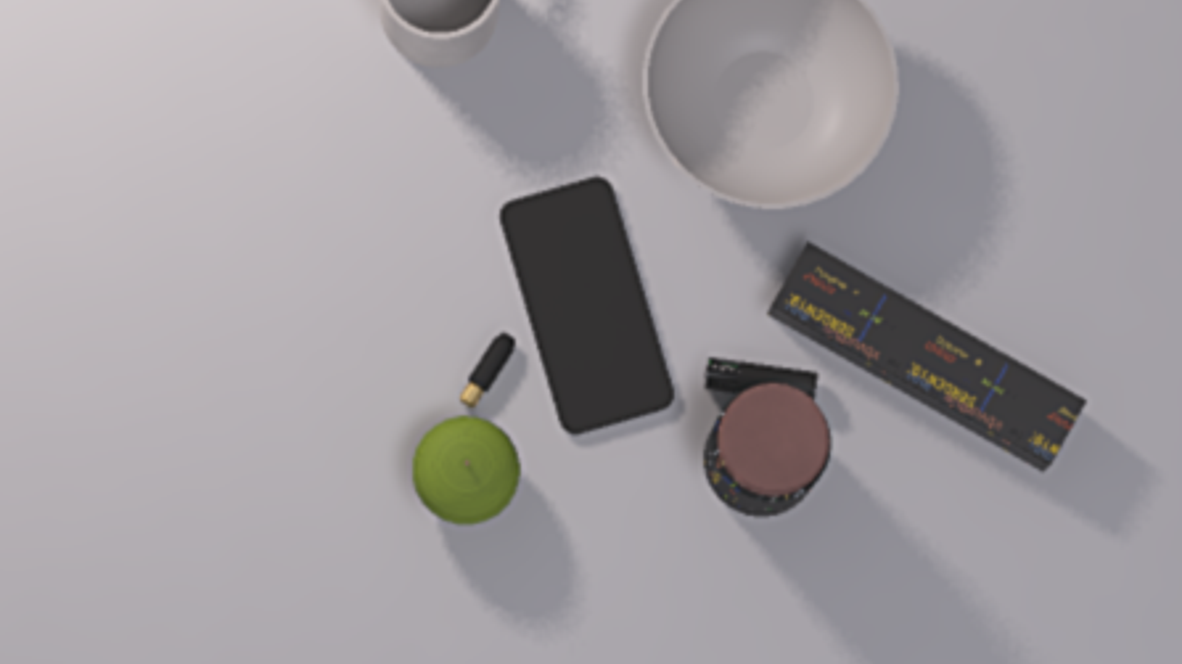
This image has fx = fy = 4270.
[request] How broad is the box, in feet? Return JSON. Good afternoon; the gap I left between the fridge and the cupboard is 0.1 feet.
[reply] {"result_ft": 0.2}
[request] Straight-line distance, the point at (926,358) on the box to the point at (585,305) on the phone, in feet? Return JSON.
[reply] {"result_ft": 0.7}
